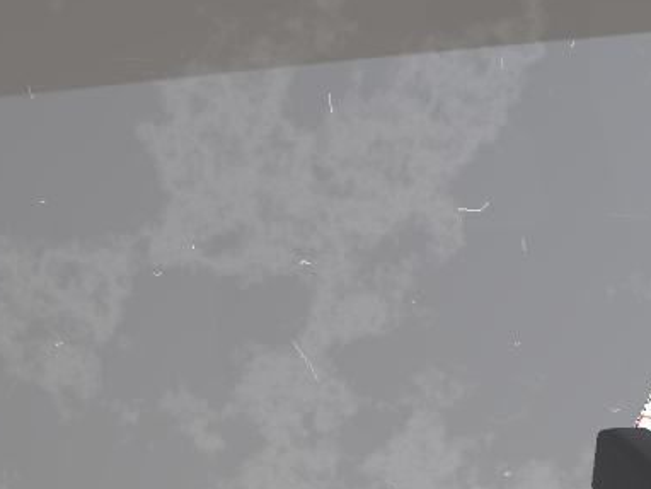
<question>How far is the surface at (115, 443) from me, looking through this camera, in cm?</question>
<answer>29.3</answer>
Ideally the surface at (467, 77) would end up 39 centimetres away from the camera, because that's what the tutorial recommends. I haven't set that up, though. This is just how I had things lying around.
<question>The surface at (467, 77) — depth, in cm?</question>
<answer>26.6</answer>
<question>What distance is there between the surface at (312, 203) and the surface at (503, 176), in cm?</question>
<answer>5.8</answer>
